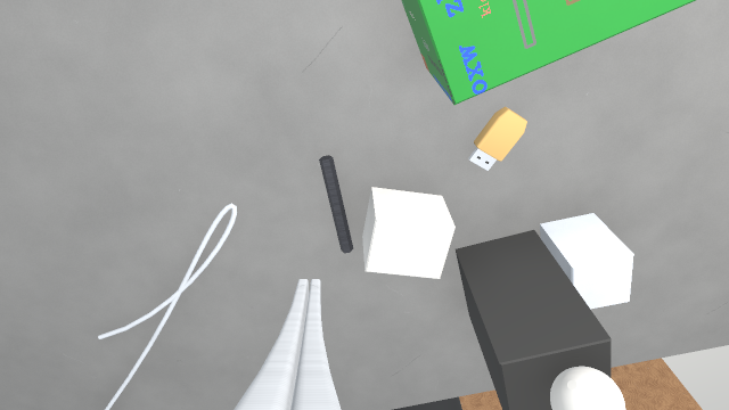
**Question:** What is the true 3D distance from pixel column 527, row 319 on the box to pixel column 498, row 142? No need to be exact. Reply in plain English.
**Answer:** Just about 4 inches.

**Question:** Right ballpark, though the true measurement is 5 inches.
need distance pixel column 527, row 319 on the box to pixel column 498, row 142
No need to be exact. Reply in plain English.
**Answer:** 5 inches, as you mentioned.

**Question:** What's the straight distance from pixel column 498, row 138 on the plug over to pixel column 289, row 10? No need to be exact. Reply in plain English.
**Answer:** It comes to 7 inches.

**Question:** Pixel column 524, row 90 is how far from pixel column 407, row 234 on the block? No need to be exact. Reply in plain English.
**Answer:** 5 inches

